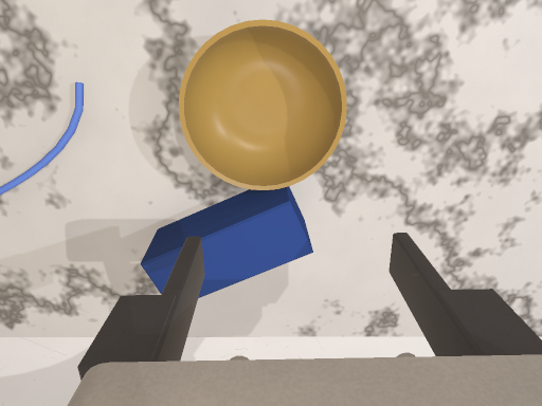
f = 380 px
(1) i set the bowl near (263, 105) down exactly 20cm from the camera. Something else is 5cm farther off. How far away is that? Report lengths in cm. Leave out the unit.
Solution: 25
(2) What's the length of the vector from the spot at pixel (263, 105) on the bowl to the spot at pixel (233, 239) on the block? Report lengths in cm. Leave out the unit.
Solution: 7.2
